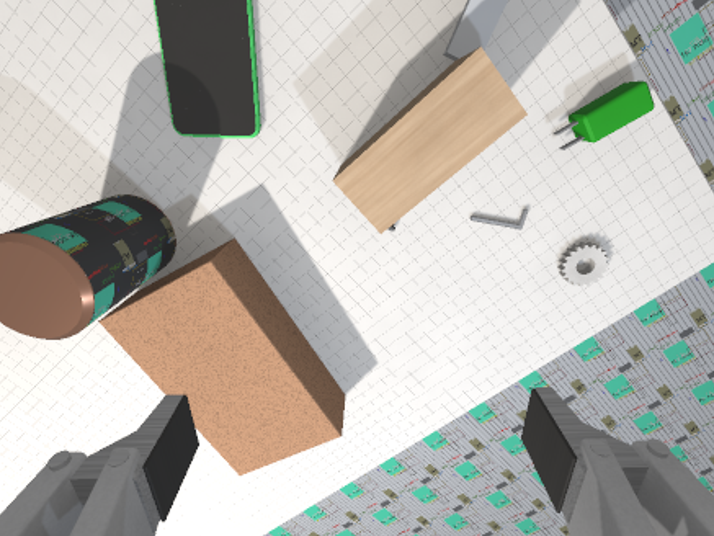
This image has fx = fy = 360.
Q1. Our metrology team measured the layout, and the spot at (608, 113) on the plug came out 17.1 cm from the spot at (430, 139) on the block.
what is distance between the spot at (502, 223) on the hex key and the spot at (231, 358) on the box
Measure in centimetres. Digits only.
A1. 31.6

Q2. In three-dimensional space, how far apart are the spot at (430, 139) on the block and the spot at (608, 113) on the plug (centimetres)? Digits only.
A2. 17.1

